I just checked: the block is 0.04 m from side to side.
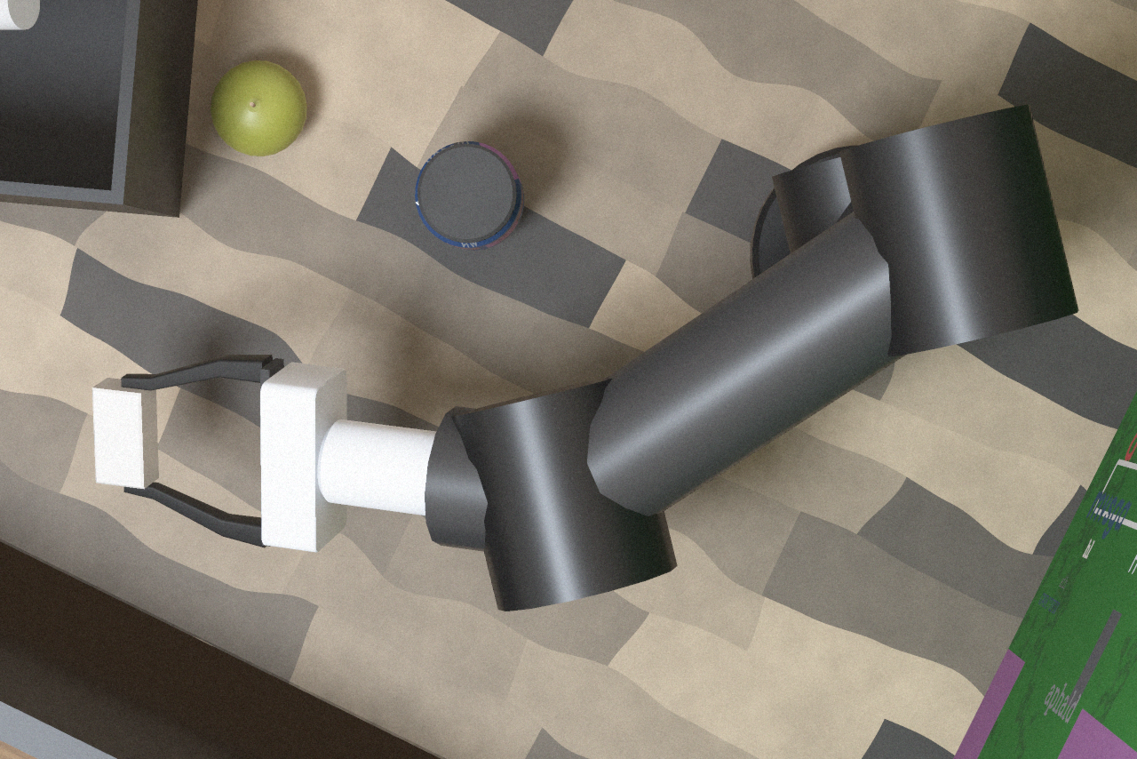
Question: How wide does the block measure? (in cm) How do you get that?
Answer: True size = 4.0 cm (given)
There's nothing to calculate: the width is 4.0 cm.
